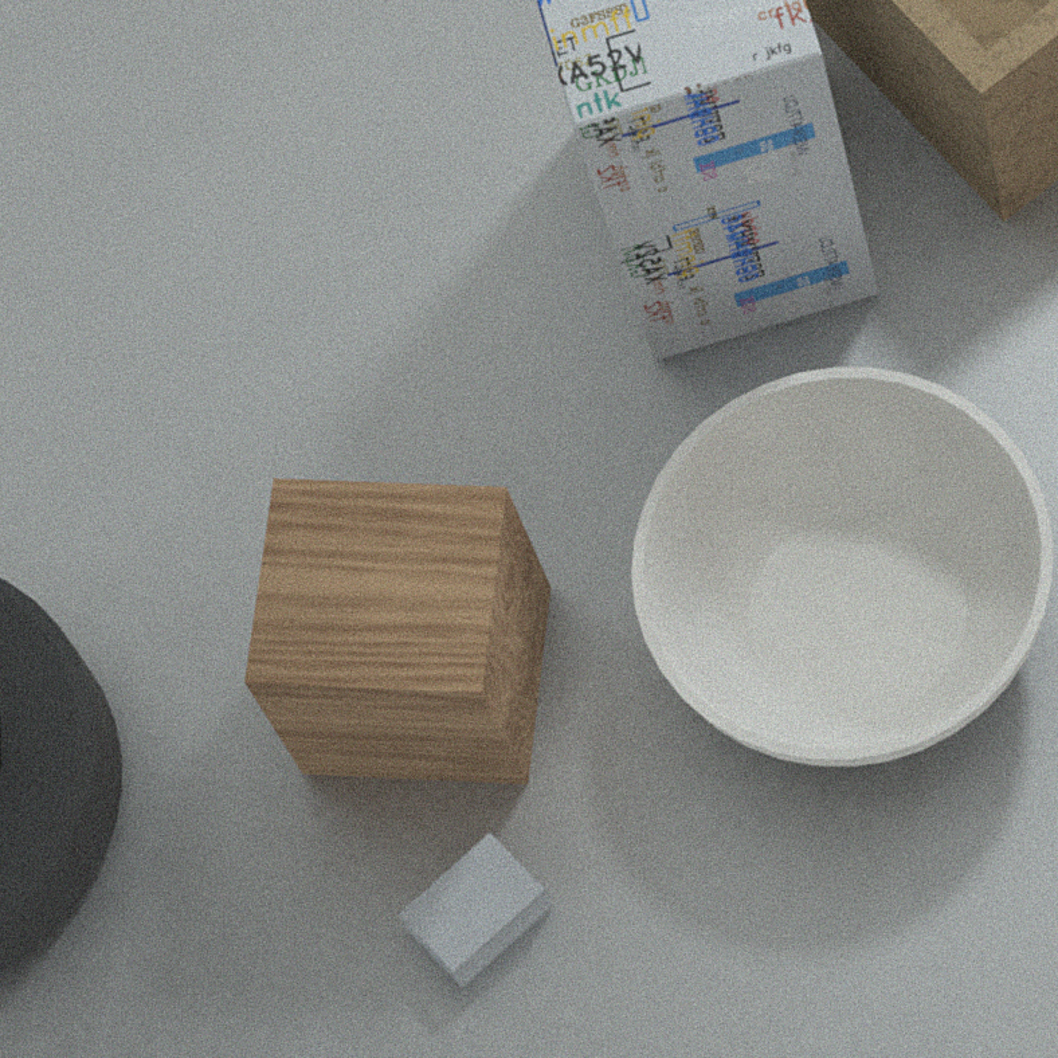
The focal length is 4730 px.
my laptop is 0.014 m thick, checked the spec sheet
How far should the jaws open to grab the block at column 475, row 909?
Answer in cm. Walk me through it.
Distance from the camera ≈ 122.0 cm
Edges: (429, 951), (522, 868)
Size in pixels = √((522 - 429)² + (951 - 868)²) = 125 px
Actual size = distance from the camera × size in pixels / focal length = 122.0 × 125 / 4730 = 3.2 cm
